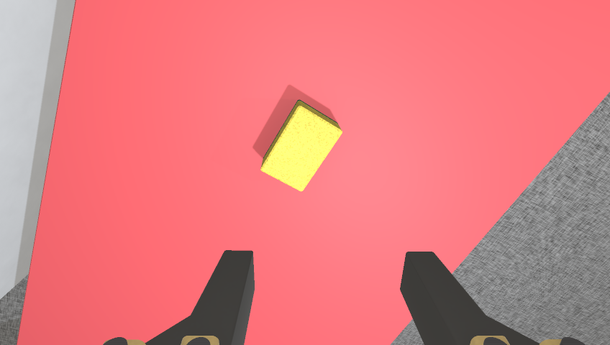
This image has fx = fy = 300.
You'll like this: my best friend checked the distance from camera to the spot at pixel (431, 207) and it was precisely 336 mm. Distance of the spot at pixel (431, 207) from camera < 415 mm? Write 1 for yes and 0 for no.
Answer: 1
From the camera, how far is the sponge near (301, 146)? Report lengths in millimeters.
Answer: 269 mm.
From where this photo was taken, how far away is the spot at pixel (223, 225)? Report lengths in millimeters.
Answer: 334 mm.
